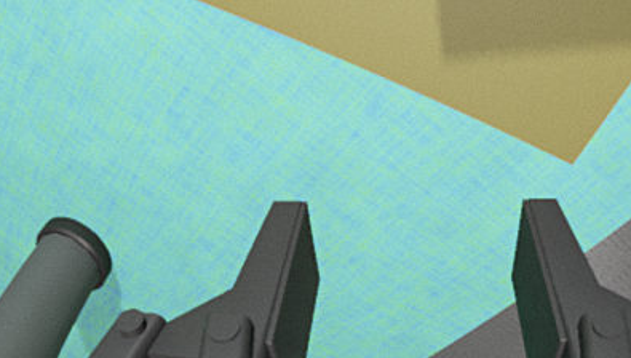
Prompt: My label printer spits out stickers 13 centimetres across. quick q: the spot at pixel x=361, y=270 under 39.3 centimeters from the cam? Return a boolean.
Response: false

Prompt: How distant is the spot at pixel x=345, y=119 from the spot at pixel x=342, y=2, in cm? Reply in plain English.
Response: Around 9.1 centimeters, point to point.

